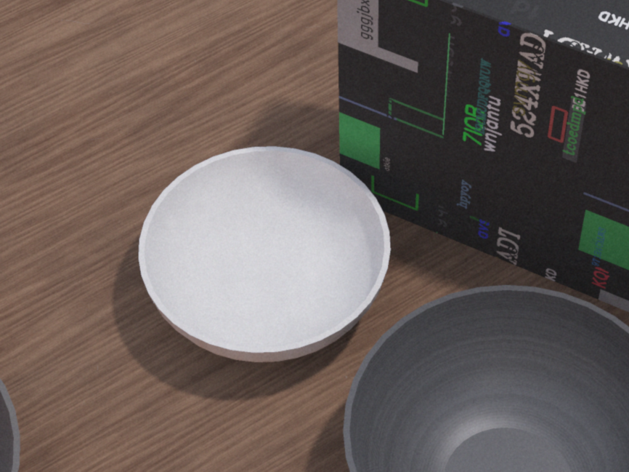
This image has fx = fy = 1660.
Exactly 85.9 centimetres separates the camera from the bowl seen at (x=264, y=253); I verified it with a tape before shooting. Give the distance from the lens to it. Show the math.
Depth ≈ 85.9 cm (from the question)
So the depth is 85.9 cm.
